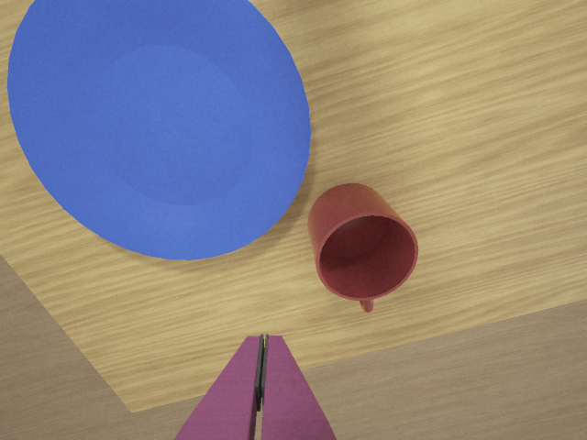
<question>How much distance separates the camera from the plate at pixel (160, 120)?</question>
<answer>271 millimeters</answer>
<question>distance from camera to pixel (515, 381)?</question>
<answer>1791 millimeters</answer>
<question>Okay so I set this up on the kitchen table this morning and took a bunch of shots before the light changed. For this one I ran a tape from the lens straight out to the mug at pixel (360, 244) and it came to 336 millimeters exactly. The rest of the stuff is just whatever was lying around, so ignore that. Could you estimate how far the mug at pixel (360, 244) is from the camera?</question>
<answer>336 millimeters</answer>
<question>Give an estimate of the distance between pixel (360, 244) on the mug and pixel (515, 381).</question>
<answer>2119 millimeters</answer>
